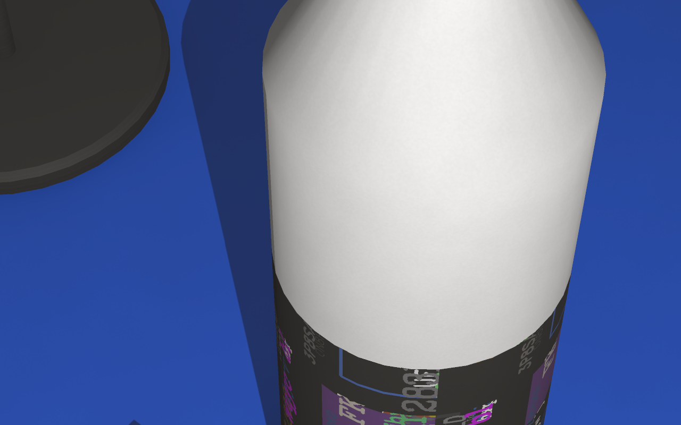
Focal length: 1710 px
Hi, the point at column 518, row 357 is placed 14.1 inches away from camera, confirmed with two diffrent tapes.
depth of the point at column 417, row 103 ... 11.7 inches.
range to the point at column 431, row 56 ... 11.5 inches.
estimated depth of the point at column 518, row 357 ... 14.1 inches.
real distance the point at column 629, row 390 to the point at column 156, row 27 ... 7.6 inches.
